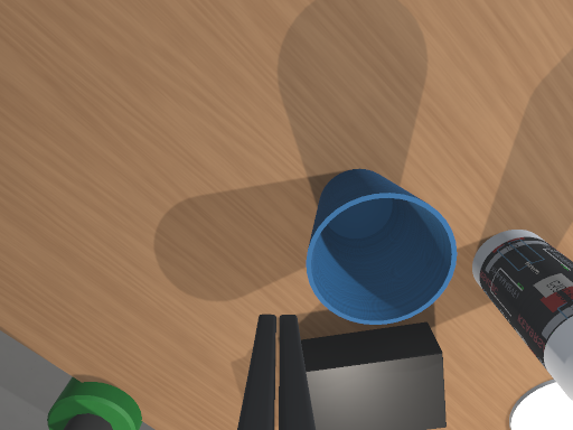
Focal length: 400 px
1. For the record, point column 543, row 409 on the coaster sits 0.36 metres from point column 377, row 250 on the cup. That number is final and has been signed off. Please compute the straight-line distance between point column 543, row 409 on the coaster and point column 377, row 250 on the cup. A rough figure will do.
0.36 metres
